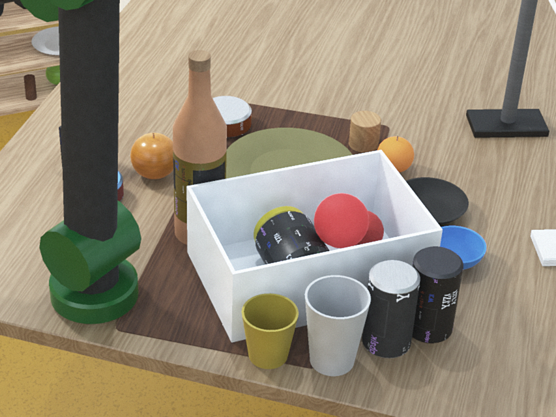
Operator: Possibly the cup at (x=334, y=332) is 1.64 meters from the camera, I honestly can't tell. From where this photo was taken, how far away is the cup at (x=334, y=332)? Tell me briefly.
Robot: I'd estimate 1.49 meters.
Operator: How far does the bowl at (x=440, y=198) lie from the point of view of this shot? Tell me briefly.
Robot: Depth: 1.87 meters.
